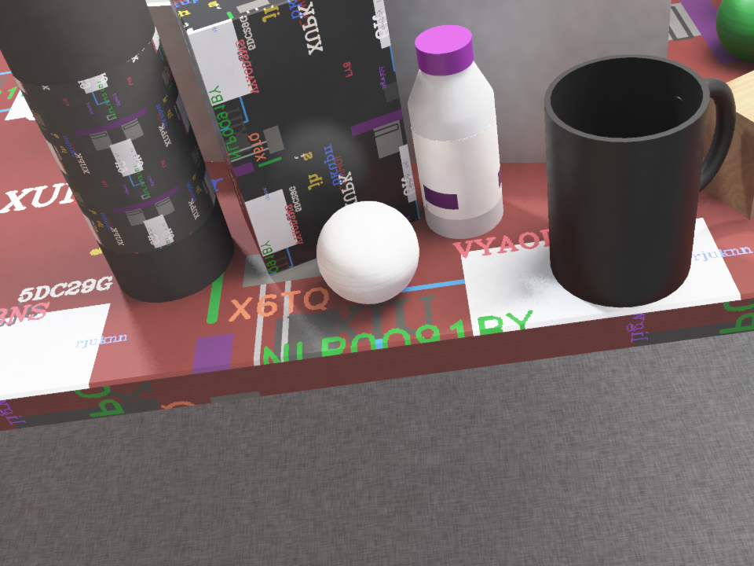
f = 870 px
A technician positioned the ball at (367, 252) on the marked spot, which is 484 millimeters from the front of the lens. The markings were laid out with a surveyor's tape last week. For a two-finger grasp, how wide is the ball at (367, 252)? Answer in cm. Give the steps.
Distance from the camera = 48.4 cm, as given
Edges: (316, 252), (419, 252)
Apparent size = 419 - 316 = 103 px
True size = distance from the camera × apparent size / focal length = 48.4 × 103 / 870 = 5.7 cm
